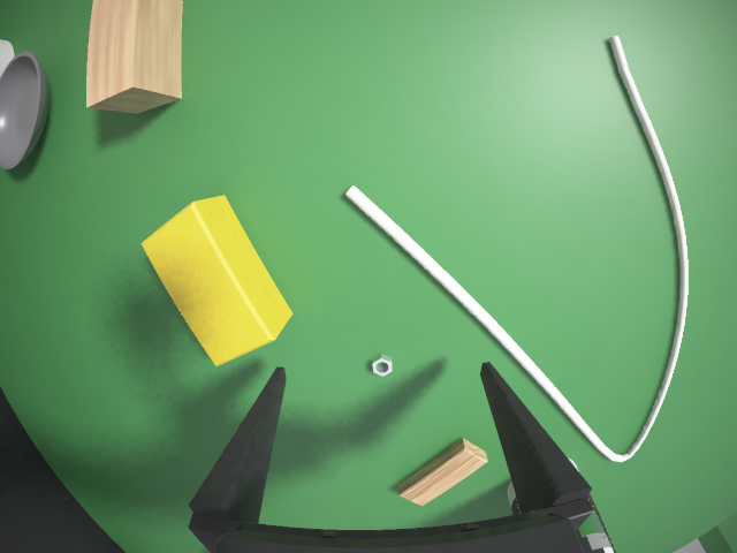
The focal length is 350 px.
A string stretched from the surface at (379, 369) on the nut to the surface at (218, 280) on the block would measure 9cm.
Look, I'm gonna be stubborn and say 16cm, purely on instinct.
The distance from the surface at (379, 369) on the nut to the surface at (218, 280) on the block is 9cm.
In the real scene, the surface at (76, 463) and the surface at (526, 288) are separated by 47cm, point to point.
